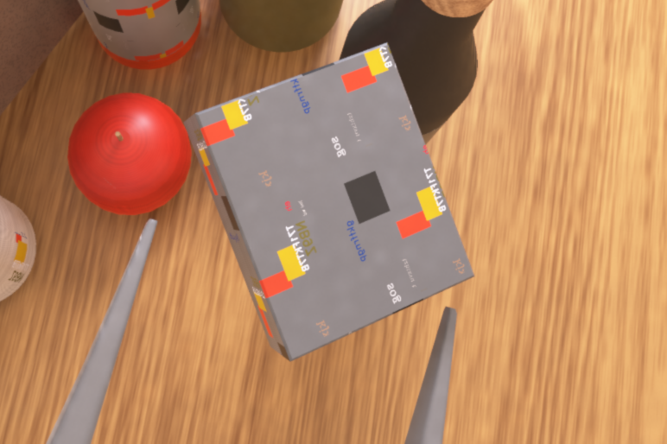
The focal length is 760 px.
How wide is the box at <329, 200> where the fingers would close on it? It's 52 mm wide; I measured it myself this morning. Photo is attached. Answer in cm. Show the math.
Physical size ≈ 5.2 cm (your figure)
No estimate is needed, so the answer is 5.2 cm.
